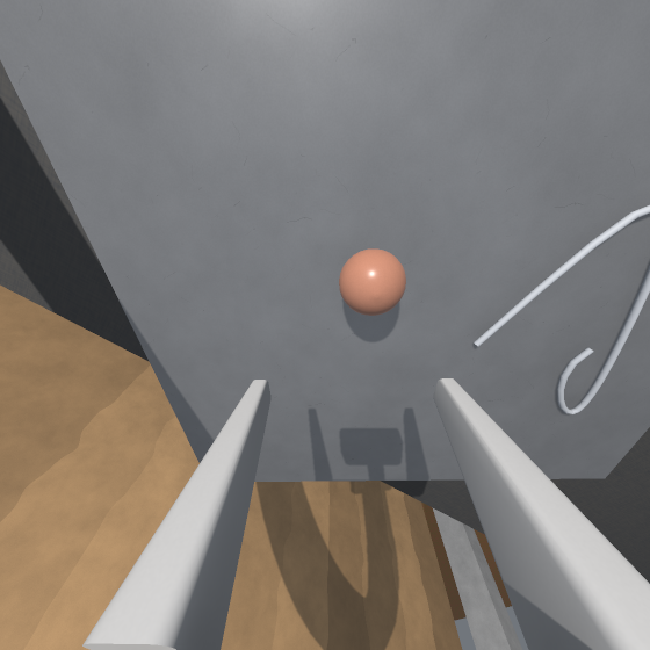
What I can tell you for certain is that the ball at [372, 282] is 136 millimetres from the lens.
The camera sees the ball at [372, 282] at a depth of 136 millimetres.
